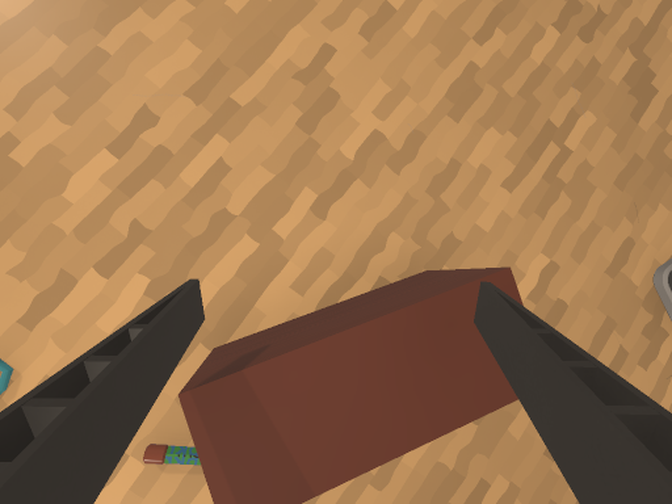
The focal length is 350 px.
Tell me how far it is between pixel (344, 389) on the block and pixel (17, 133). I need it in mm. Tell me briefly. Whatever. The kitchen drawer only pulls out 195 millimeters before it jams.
About 182 millimeters apart.
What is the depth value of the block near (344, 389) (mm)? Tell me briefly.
110 millimeters or so.
